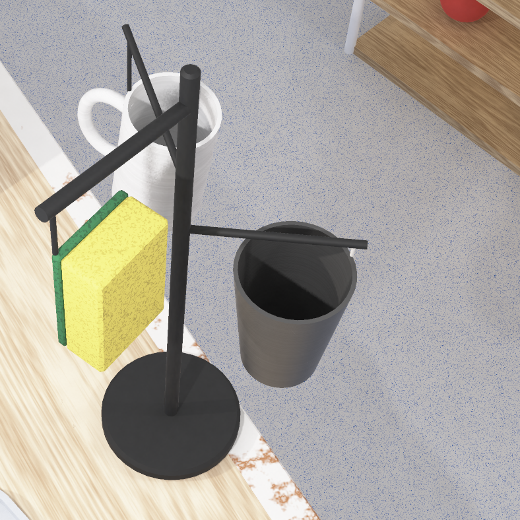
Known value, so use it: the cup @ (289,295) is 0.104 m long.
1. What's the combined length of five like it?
0.52 m
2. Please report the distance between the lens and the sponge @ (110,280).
0.723 m
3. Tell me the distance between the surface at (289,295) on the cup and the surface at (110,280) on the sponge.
0.239 m
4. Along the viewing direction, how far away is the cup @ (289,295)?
0.928 m
